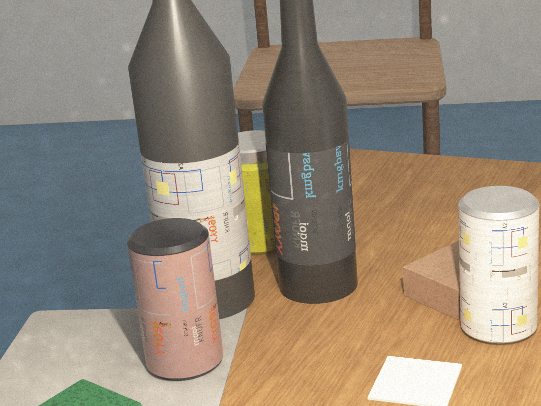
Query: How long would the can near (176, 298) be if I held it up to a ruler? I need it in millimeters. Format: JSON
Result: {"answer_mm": 133}
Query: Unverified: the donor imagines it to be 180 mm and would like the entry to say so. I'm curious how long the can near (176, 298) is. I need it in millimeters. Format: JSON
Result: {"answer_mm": 133}
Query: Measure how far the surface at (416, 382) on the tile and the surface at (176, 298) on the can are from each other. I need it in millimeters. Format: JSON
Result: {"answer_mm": 203}
